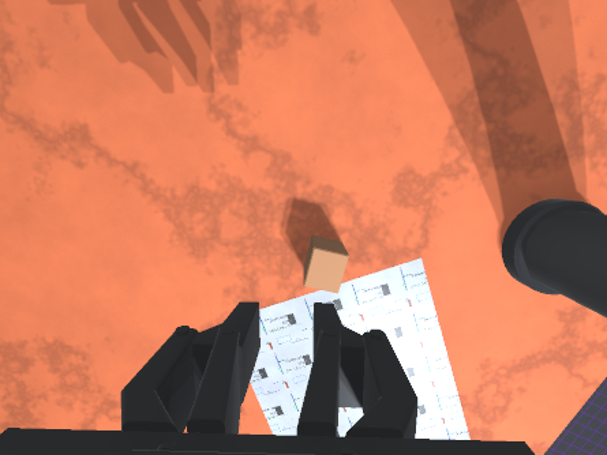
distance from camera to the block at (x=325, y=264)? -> 24.2 centimeters
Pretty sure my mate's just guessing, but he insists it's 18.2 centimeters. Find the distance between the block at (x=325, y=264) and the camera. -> 24.2 centimeters
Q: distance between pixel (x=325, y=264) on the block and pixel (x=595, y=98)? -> 28 centimeters
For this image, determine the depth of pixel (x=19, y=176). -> 27.2 centimeters
